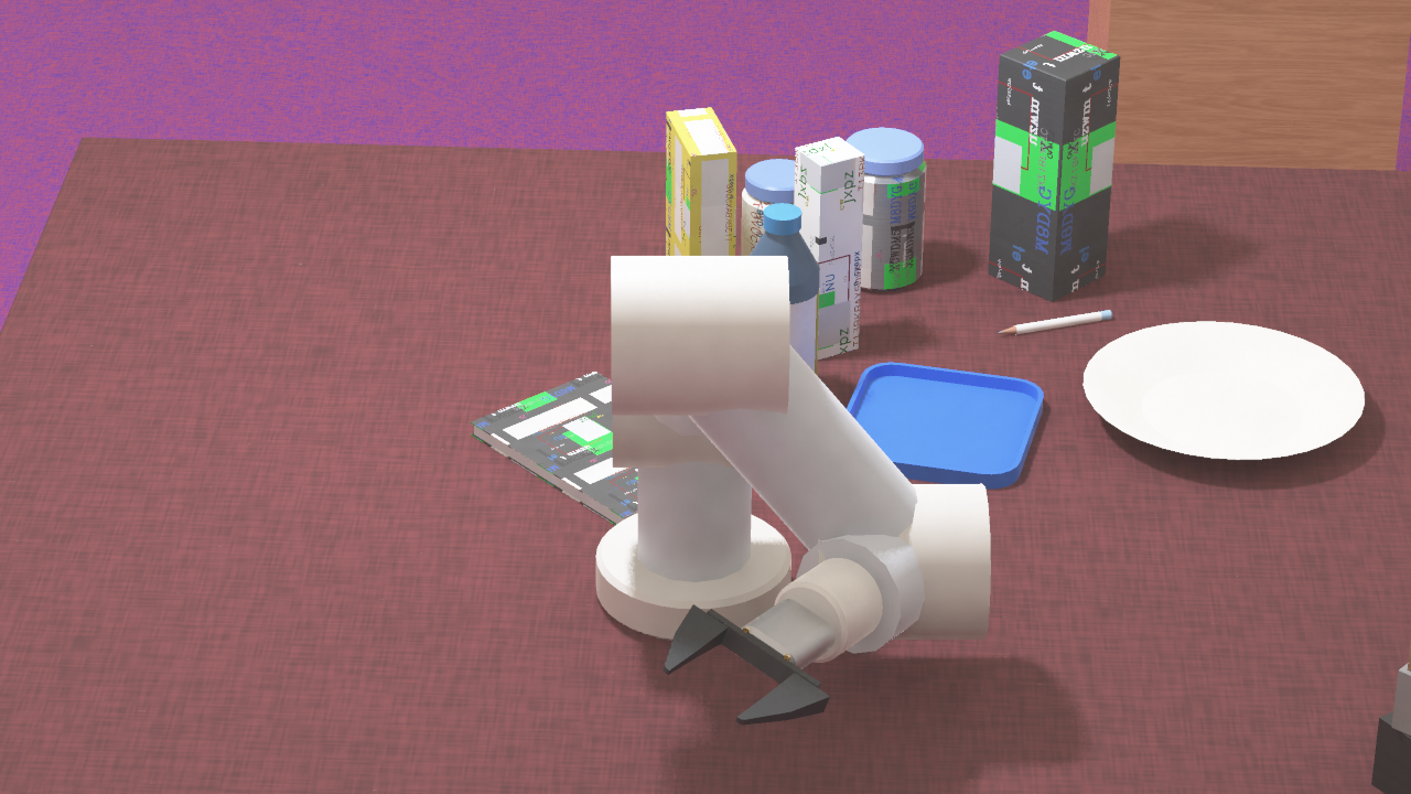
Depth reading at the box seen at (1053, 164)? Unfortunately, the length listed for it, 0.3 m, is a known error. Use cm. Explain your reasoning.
Physical size ≈ 22.2 cm
Edges: (1043, 297), (1061, 33)
Apparent size = sqrt((1061 - 1043)^2 + (297 - 33)^2) = 265 px
Focal length ≈ 3780 px
Distance = focal length * physical size / apparent size = 3780 * 22.2 / 265 = 316.7 cm
